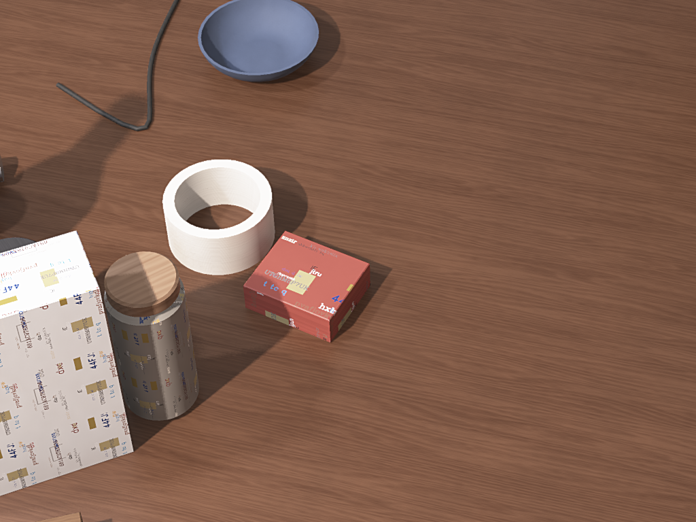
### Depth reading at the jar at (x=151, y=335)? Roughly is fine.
About 1.3 metres from the camera.

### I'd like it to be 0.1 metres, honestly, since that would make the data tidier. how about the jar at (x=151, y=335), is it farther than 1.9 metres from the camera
No.

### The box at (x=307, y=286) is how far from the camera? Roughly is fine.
The box at (x=307, y=286) sits about 1.4 metres away.

